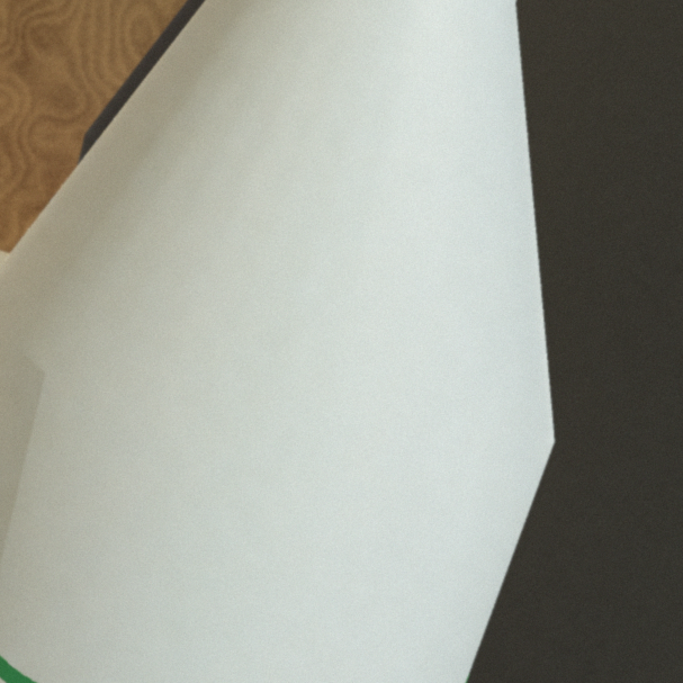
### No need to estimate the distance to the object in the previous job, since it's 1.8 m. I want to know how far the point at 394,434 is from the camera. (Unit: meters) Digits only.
0.151

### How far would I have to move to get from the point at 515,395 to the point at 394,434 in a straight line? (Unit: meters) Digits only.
0.02

